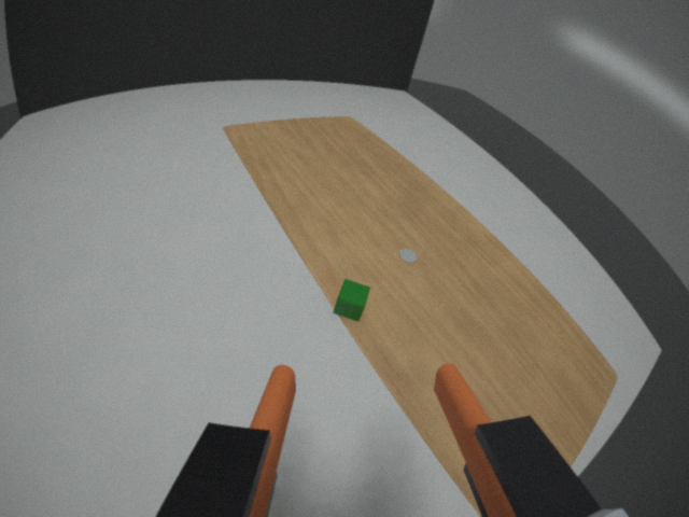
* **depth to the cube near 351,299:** 26.4 centimeters
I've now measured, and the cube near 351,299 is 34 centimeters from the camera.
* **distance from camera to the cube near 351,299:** 34 centimeters
